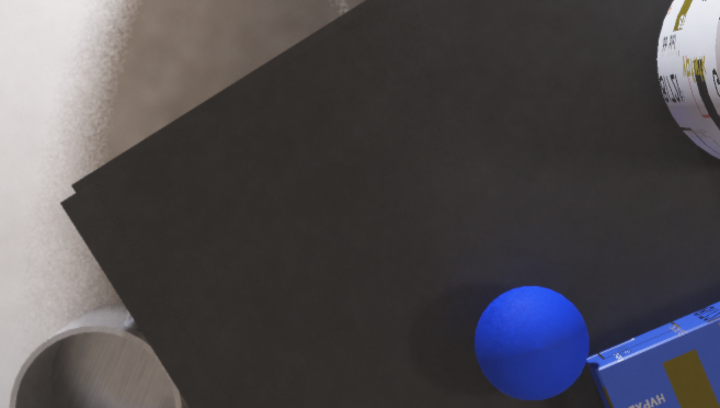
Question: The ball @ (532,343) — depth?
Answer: 59.7 cm

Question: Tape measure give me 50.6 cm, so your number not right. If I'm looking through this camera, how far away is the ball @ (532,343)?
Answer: 50.6 cm

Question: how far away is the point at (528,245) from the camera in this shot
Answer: 54.1 cm

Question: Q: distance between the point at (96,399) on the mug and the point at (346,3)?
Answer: 22.3 cm

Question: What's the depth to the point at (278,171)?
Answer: 53.9 cm

